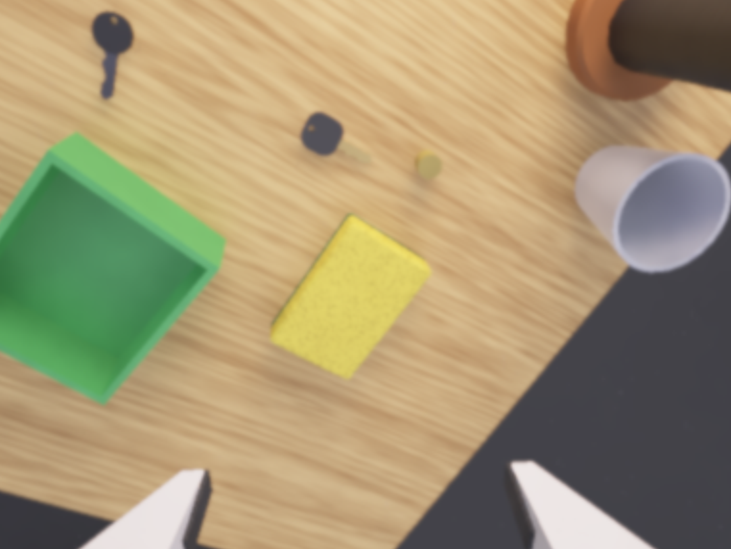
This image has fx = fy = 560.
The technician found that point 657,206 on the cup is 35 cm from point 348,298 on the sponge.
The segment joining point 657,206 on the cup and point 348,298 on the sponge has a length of 35 cm.
